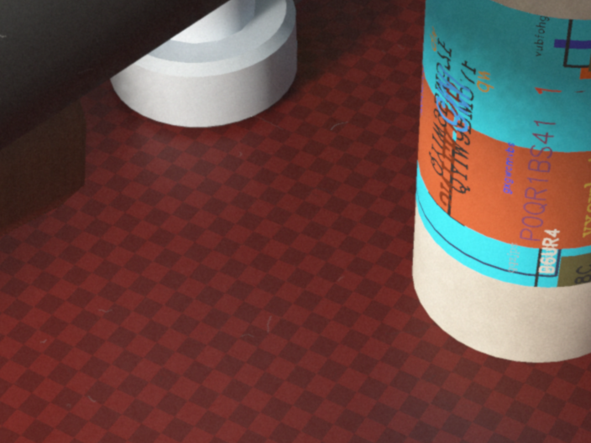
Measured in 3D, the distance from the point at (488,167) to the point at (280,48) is 17 centimeters.
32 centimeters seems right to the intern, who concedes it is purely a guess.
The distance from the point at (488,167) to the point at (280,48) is 17 centimeters.
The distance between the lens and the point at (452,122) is 50 centimeters.
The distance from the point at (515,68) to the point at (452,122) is 4 centimeters.
